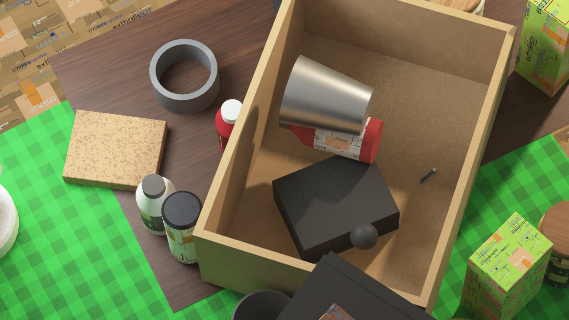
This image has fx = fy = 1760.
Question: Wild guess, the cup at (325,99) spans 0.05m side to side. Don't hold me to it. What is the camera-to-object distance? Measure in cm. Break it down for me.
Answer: True size ≈ 7.6 cm
Edge pixels: (318, 129), (337, 71)
Size in the image = √((337 − 318)² + (129 − 71)²) = 61 px
Distance from the camera = focal length × true size / size in the image = 1760 × 7.6 / 61 = 219.3 cm
